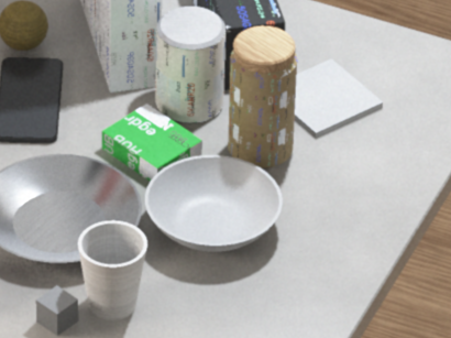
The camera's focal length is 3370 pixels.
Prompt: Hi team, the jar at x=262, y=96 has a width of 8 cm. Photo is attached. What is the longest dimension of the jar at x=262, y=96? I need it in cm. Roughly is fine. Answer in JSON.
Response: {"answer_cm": 18}

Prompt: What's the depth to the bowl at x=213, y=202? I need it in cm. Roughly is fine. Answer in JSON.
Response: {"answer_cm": 416}

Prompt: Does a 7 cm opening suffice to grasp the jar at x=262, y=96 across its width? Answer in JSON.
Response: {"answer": false}

